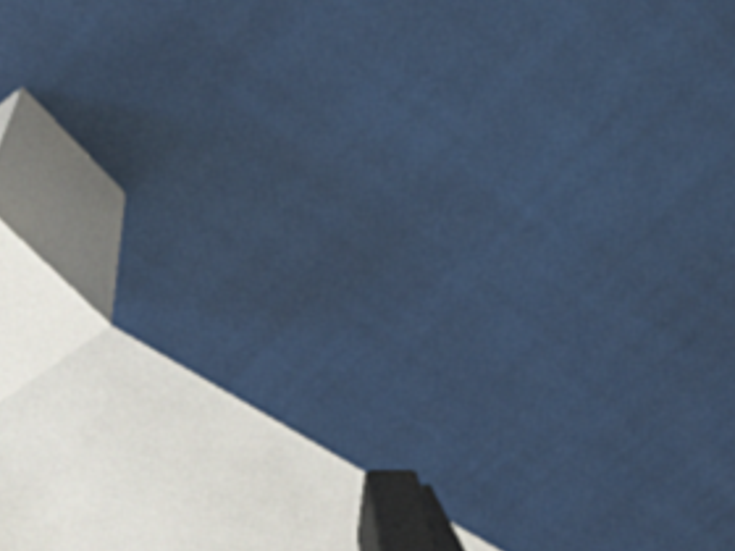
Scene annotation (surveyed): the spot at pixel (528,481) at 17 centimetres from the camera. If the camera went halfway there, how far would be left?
8.5 centimetres
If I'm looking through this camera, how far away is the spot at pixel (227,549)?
About 16.9 centimetres
